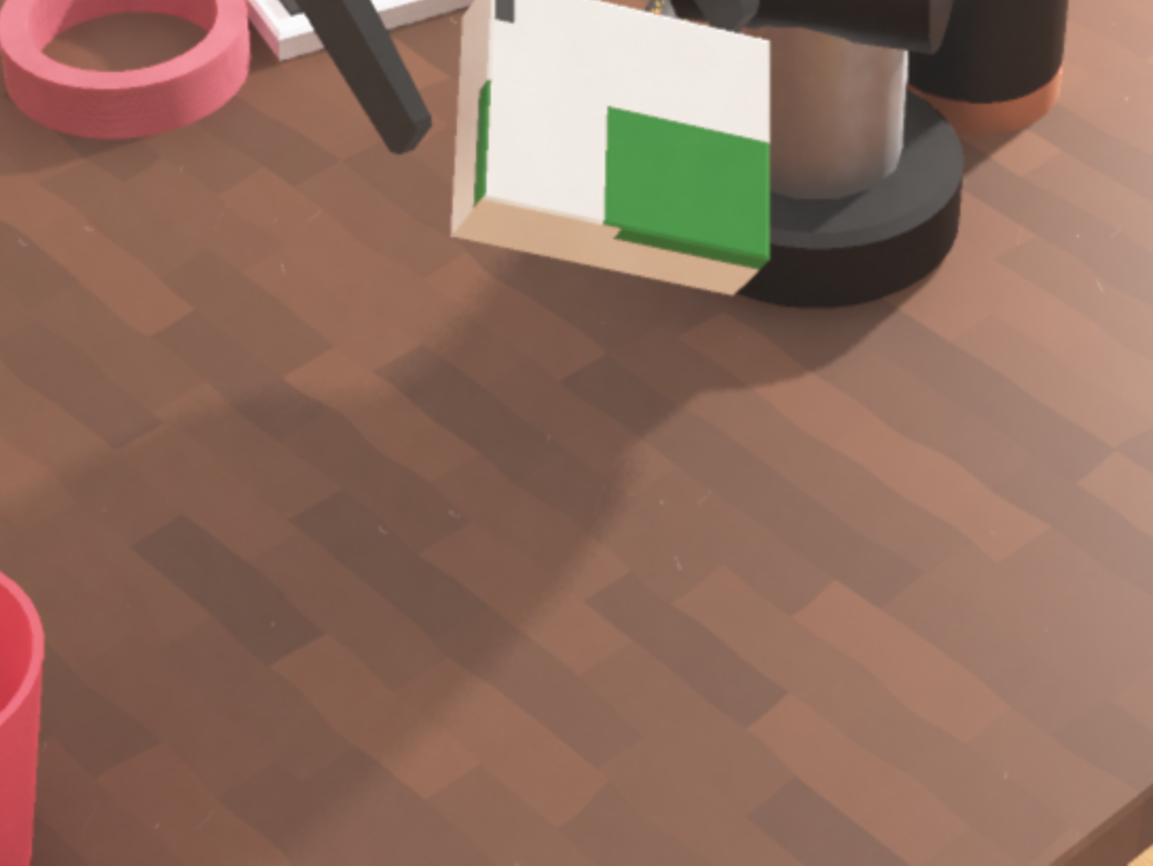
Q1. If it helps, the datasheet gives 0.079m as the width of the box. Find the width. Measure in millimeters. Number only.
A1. 79

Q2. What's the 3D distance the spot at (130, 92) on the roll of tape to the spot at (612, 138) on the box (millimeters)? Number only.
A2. 513

